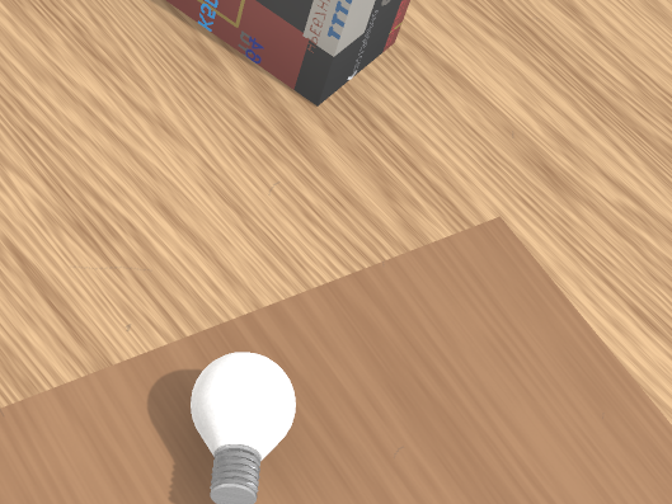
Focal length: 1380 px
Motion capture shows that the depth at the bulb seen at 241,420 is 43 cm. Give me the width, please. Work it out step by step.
Depth = 43.0 cm (as stated)
Edges: (191, 407), (275, 446)
Size in the image = √((275 - 191)² + (446 - 407)²) = 93 px
Physical size = depth × size in the image / focal length = 43.0 × 93 / 1380 = 2.9 cm
